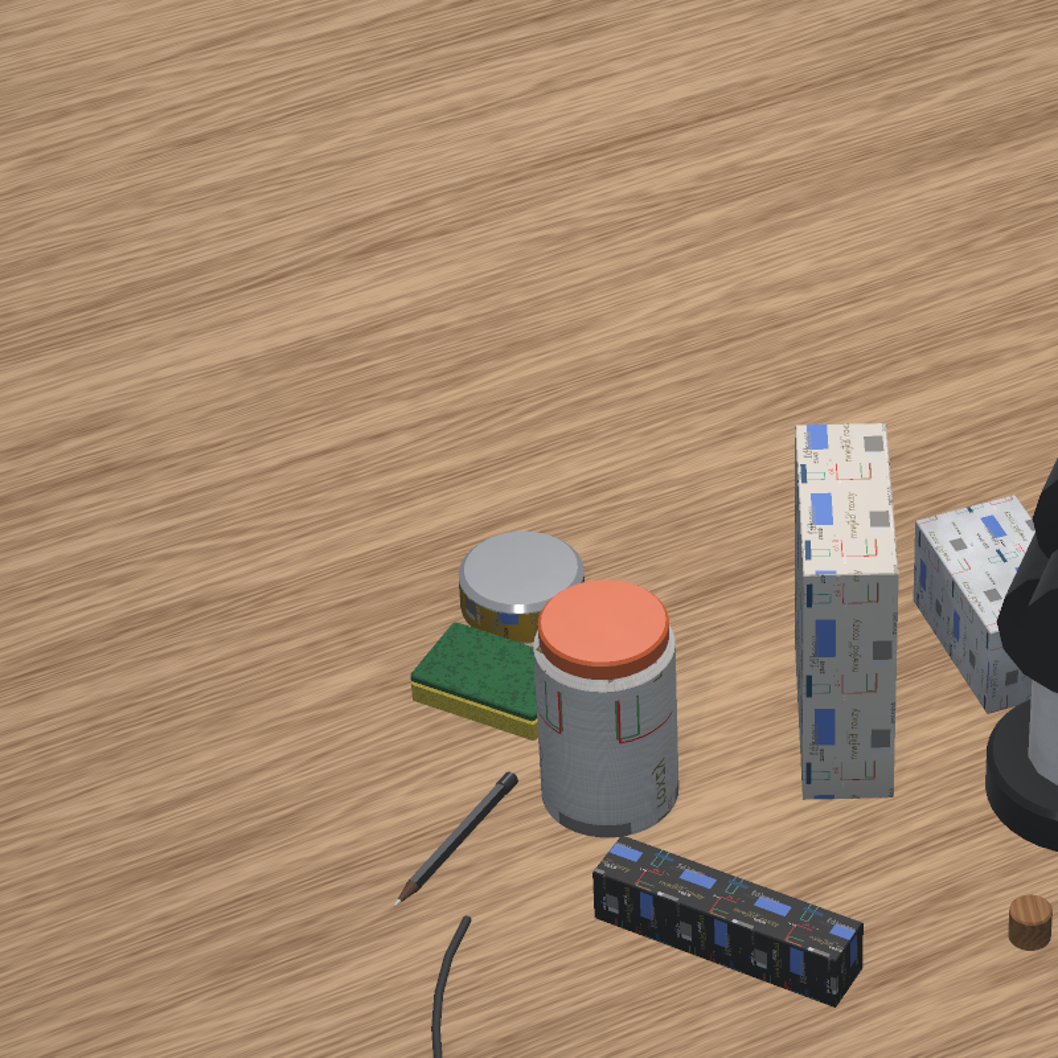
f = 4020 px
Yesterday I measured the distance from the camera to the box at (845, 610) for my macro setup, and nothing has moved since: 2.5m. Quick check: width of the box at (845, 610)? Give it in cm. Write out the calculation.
Depth = 250.0 cm (from the question)
Opposite edges: (795, 611), (897, 611)
Size in pixels = 897 - 795 = 102 px
Physical size = depth · size in pixels / focal length = 250.0 · 102 / 4020 = 6.3 cm
